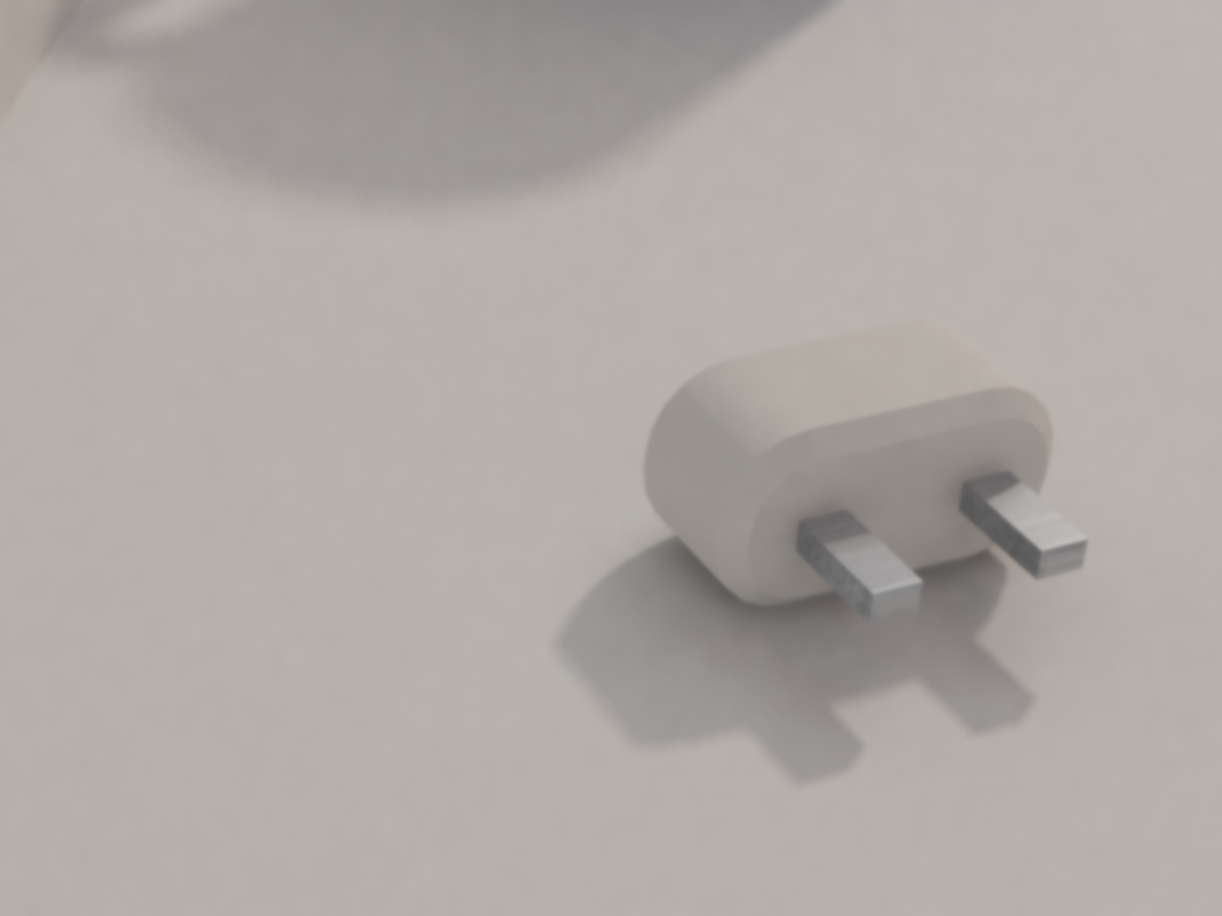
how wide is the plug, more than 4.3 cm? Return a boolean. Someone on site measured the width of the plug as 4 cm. false
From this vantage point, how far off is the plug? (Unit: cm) roughly 26.4 cm
